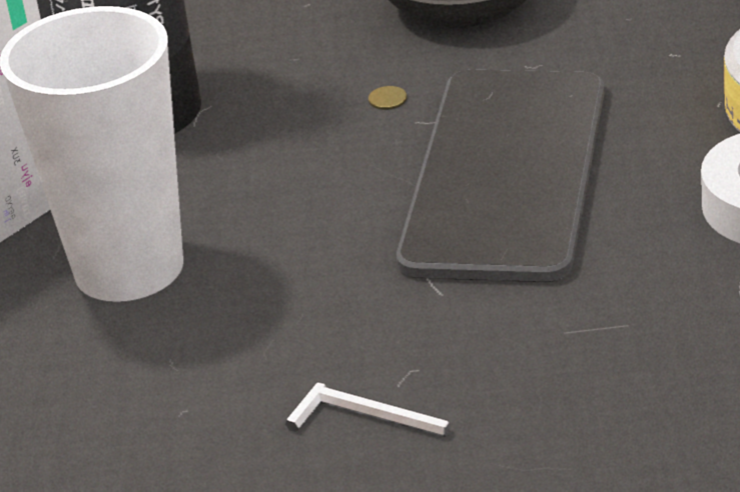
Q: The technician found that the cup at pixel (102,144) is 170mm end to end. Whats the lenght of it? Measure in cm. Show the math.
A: Physical size ≈ 17.0 cm (as stated)
So the length is 17.0 cm.
